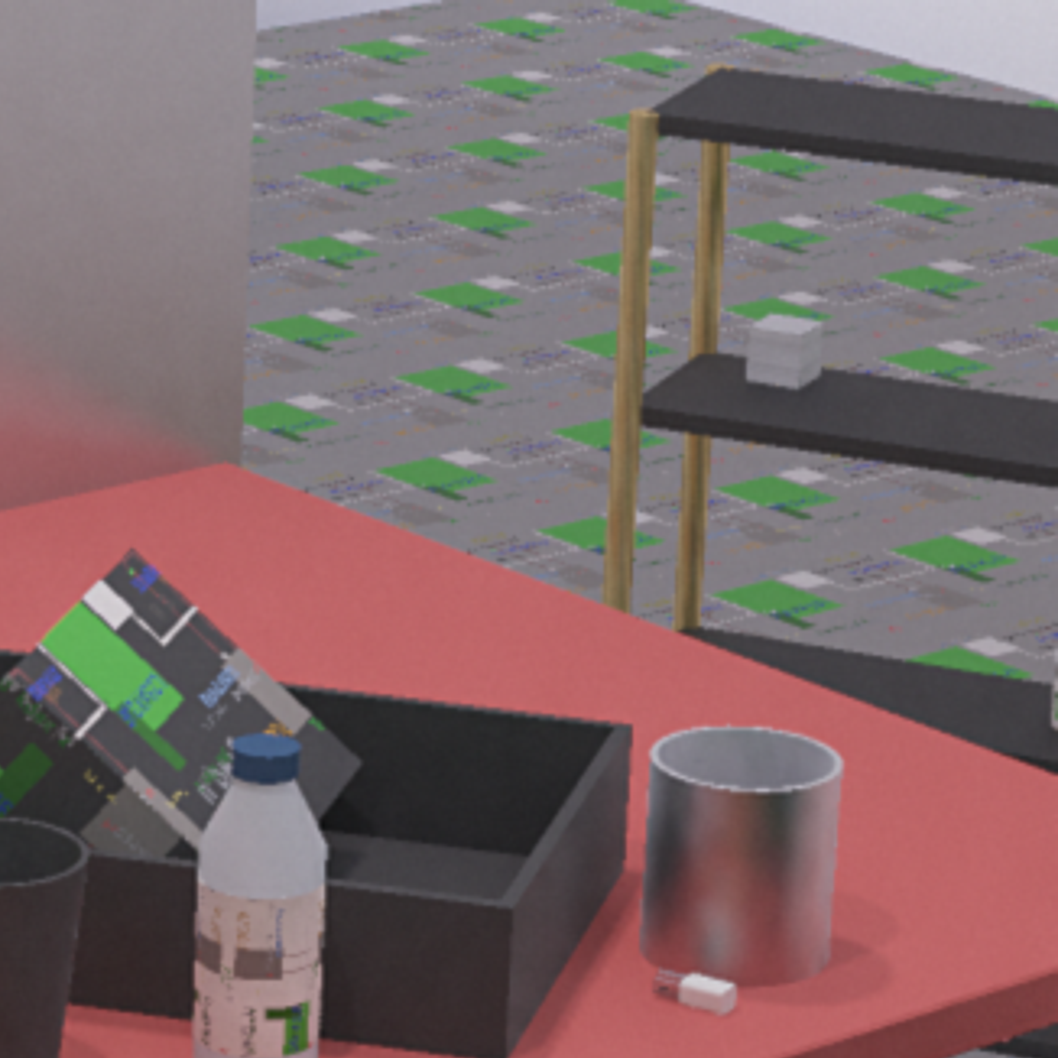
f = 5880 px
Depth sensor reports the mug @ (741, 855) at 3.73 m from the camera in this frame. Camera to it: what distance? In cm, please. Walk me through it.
Depth = 373.0 cm, as given
So the depth is 373.0 cm.
